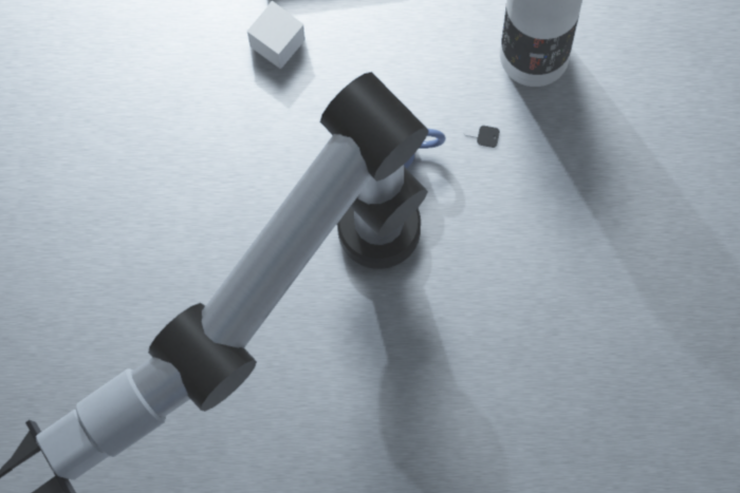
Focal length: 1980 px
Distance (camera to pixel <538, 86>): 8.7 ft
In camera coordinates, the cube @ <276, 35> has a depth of 8.6 ft.
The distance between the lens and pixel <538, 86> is 8.7 ft.
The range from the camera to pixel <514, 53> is 8.4 ft.
